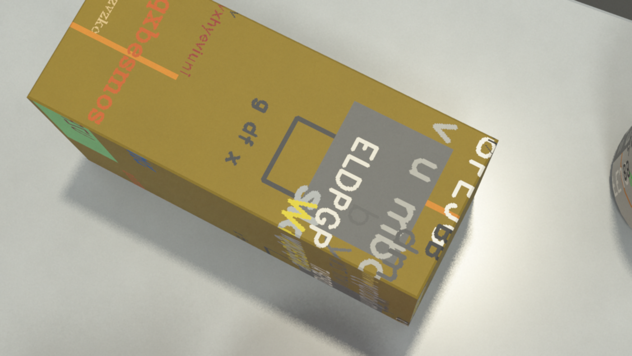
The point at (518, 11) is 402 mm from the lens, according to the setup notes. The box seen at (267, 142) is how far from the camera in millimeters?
Approximately 317 mm

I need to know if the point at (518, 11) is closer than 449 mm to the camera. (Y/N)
Y

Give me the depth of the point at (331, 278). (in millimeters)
Approximately 362 mm

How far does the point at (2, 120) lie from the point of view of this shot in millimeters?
Approximately 401 mm

